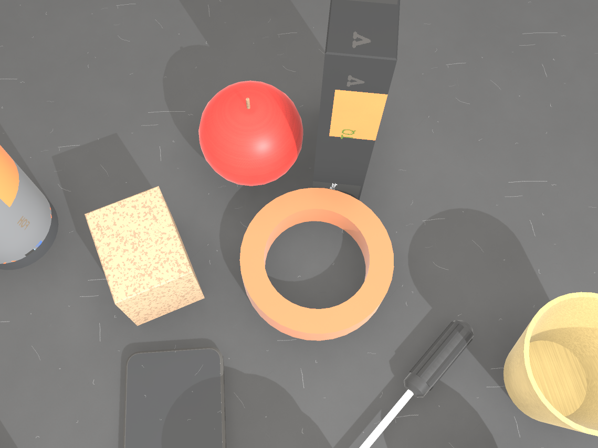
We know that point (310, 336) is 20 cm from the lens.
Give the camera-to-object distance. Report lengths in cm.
20
